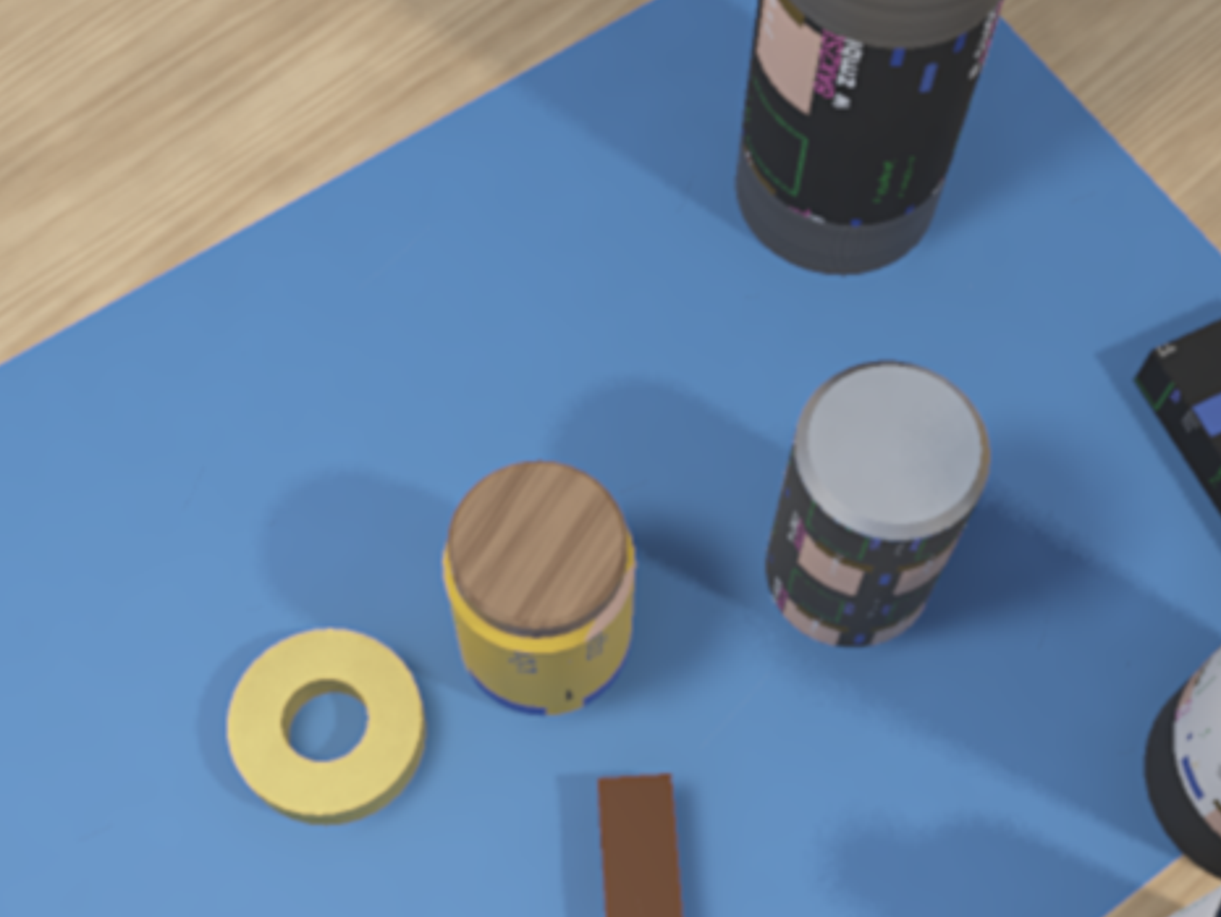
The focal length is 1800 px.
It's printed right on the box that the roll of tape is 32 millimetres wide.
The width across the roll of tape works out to 32 millimetres.
